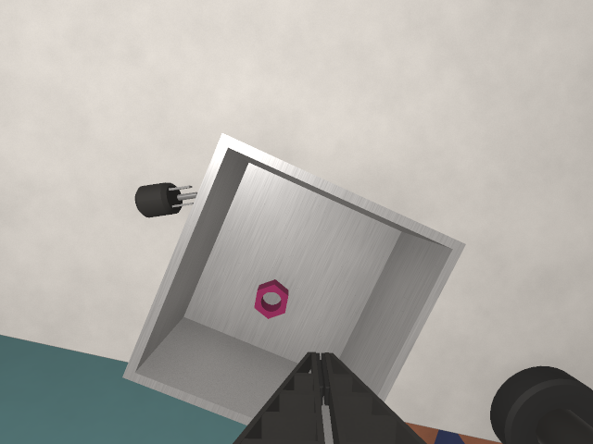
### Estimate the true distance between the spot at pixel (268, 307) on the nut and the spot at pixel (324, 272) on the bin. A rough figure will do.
Approx. 2 inches.

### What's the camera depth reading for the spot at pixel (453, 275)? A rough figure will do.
Approx. 9 inches.

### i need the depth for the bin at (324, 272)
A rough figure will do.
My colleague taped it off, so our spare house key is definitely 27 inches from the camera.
Approx. 9 inches.

